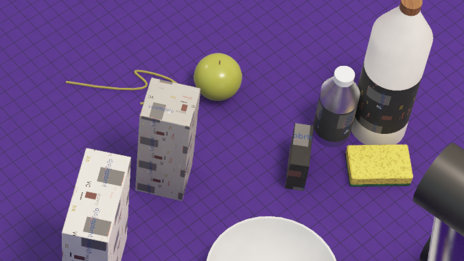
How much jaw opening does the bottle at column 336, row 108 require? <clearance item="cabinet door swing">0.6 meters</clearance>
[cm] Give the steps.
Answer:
Depth ≈ 233.8 cm
Endpoints: (318, 101), (355, 111)
Span in the image = √((355 - 318)² + (111 - 101)²) = 38 px
Focal length ≈ 1560 px
Physical span = depth · span in the image / focal length = 233.8 · 38 / 1560 = 5.7 cm
